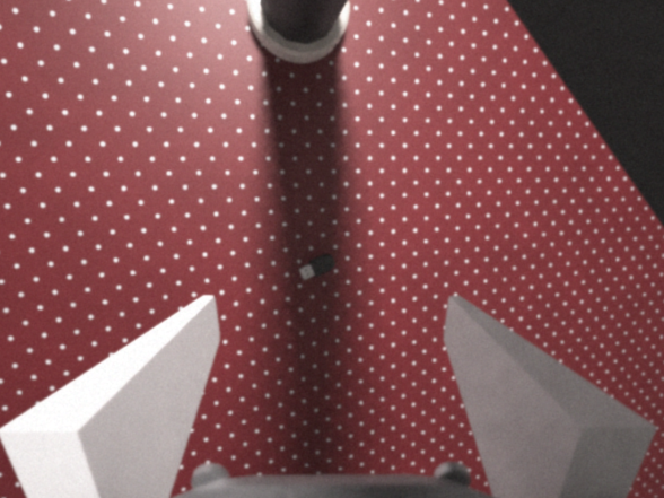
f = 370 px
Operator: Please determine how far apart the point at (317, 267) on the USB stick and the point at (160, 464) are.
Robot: about 292 millimetres
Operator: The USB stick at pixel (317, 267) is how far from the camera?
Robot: about 374 millimetres
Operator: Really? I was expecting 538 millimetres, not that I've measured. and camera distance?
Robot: about 374 millimetres
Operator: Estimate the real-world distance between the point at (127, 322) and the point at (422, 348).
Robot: about 306 millimetres
